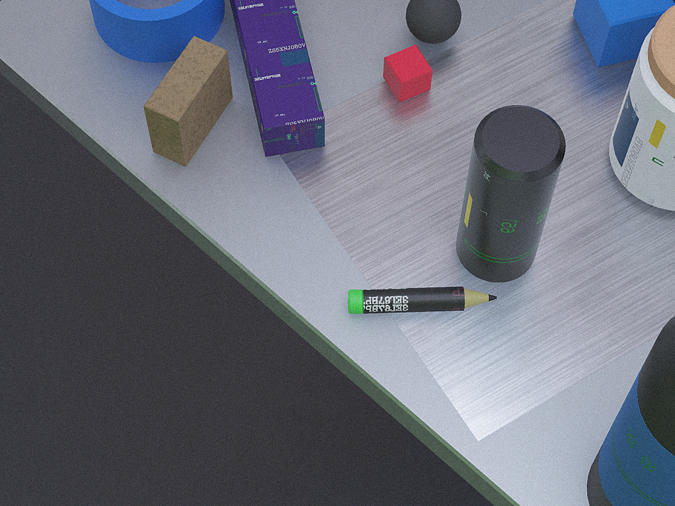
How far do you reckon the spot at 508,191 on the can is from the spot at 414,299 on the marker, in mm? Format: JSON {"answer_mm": 115}
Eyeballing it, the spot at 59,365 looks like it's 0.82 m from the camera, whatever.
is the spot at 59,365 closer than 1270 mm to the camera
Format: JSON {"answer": false}
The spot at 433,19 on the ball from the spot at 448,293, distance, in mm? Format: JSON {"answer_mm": 207}
